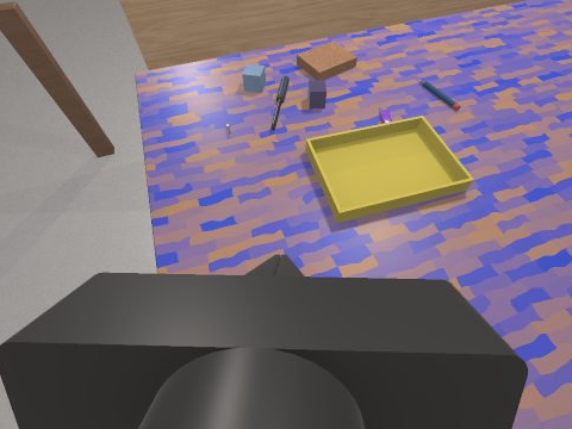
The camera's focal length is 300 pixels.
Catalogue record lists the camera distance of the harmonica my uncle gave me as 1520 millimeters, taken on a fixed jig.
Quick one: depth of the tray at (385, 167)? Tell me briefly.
Approximately 480 millimeters.
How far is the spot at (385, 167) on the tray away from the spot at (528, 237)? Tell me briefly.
Around 218 millimeters, point to point.
